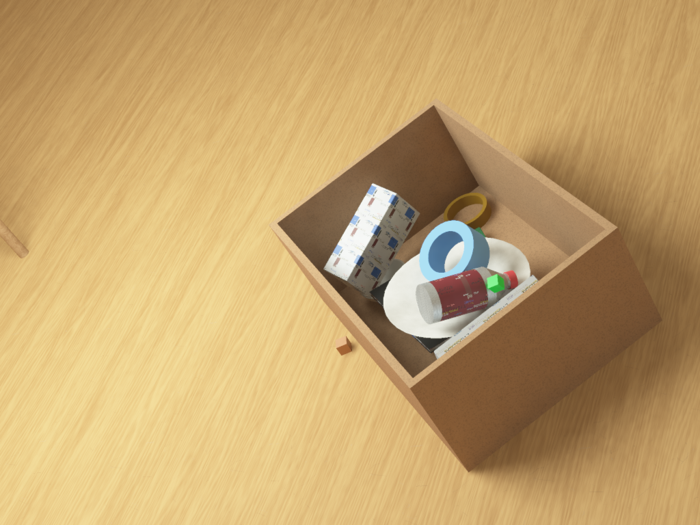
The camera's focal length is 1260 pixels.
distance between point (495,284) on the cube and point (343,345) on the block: 0.4 m
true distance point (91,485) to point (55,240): 0.9 m
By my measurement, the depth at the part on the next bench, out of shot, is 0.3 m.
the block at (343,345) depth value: 2.3 m
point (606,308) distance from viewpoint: 2 m
